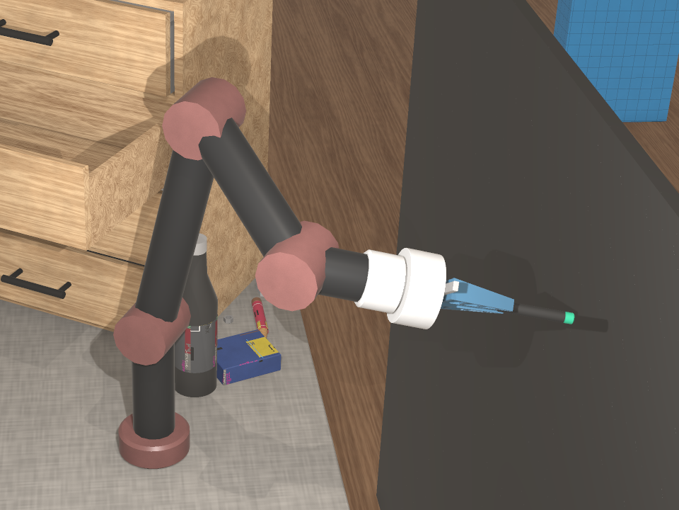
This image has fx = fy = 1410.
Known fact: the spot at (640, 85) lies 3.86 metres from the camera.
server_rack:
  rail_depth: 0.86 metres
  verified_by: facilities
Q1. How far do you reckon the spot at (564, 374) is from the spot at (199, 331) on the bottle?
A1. It comes to 0.37 metres.

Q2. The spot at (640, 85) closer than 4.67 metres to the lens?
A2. Yes.

